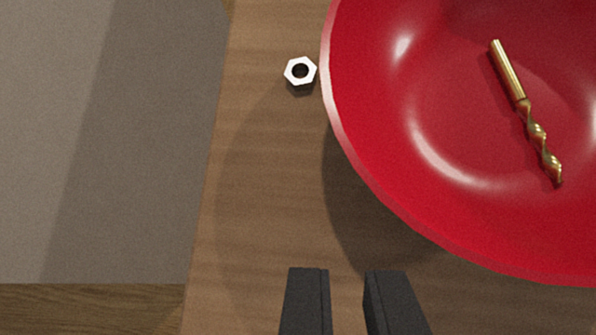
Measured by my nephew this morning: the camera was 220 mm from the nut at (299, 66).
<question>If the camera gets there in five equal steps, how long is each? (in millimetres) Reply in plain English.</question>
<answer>That comes to 44 mm.</answer>
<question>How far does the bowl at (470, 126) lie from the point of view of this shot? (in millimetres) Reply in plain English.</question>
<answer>Depth: 199 mm.</answer>
